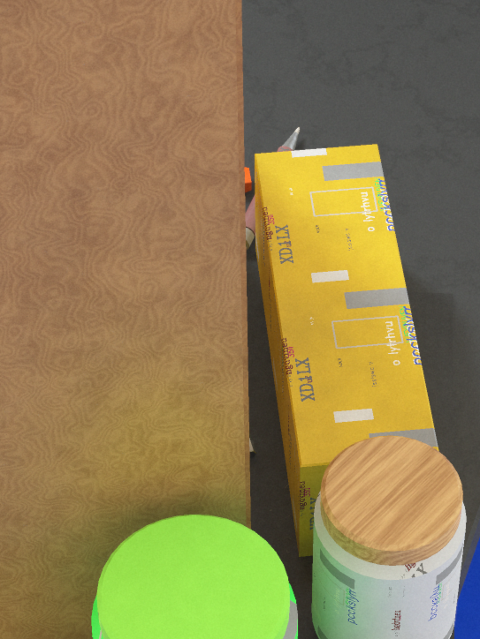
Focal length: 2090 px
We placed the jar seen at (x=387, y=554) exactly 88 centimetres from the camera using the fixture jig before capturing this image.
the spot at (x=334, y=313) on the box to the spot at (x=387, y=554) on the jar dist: 15.9 centimetres
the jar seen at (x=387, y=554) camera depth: 88 centimetres
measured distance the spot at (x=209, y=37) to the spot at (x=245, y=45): 54.2 centimetres
